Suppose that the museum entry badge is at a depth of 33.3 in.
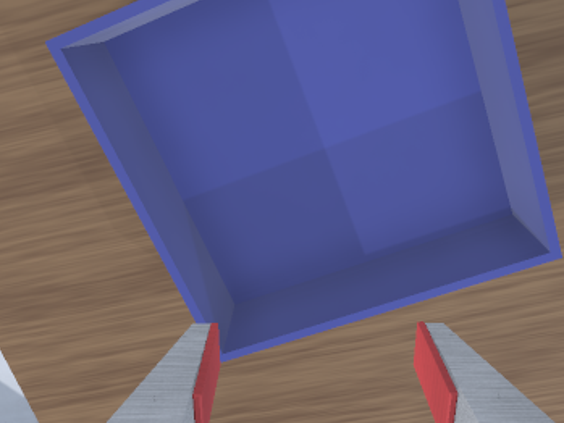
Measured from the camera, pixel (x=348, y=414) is 20.5 in away.
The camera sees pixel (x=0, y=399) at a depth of 60.8 in.
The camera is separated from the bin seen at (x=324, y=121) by 15.9 in.
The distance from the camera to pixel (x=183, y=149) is 16.5 in.
